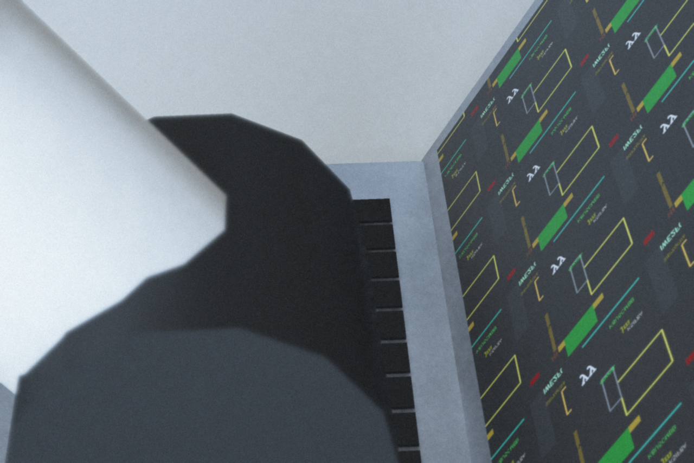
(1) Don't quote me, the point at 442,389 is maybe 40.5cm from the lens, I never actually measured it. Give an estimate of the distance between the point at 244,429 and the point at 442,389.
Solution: 31.3cm
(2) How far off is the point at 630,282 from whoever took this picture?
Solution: 47.7cm
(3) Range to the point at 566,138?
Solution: 55.9cm
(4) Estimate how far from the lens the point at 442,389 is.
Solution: 54.9cm
